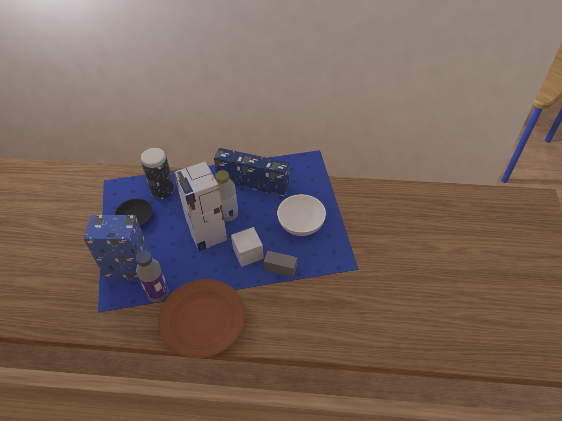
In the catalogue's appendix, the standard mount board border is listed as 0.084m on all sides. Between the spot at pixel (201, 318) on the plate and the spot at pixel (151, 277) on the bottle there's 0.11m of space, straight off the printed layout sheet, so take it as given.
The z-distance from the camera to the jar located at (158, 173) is 0.965m.
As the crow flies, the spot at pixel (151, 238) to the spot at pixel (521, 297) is 0.66m.
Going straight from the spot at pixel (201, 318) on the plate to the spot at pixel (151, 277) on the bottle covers 0.11m.
